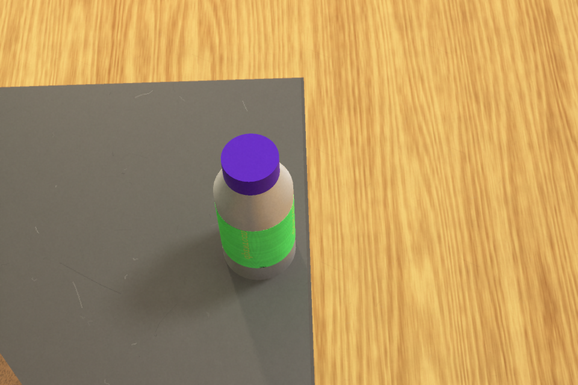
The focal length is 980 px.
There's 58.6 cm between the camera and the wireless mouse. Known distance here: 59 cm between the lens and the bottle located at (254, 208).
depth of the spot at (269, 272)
65.3 cm from the camera.
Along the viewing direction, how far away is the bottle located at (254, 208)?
According to the information above, 59 cm.
